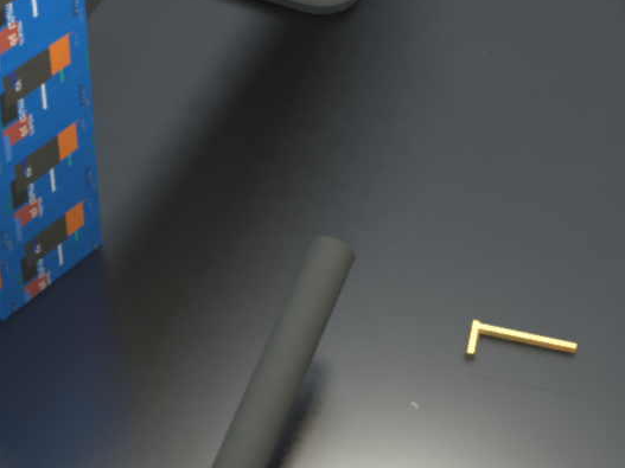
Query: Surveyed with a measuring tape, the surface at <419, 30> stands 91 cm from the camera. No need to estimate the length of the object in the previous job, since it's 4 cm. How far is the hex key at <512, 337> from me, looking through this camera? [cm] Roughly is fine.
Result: 76 cm
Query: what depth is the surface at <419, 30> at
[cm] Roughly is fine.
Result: 91 cm
